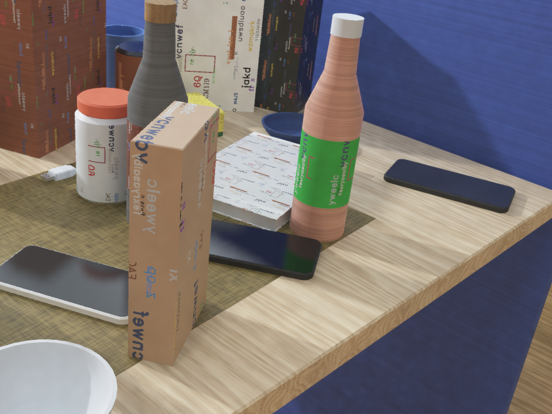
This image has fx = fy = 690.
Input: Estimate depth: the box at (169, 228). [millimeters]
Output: 482
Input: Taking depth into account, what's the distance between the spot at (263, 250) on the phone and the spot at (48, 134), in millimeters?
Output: 346
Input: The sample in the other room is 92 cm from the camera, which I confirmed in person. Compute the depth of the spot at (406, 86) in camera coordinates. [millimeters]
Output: 1061
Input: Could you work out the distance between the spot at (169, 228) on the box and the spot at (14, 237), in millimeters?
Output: 273
